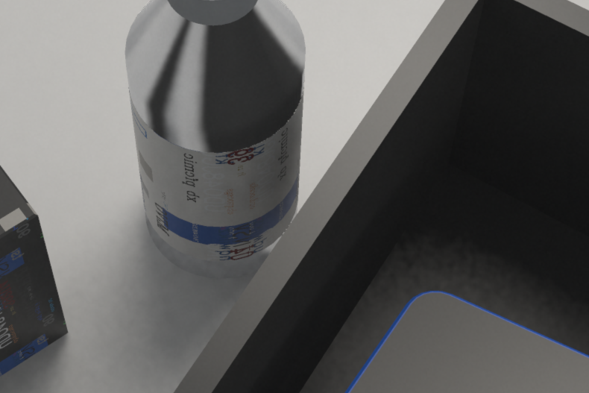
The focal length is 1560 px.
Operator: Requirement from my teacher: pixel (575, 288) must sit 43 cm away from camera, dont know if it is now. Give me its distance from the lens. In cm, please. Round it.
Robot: 59 cm
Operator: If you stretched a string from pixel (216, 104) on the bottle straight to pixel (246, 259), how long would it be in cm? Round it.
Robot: 11 cm
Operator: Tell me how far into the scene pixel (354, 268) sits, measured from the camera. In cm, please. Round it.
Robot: 55 cm
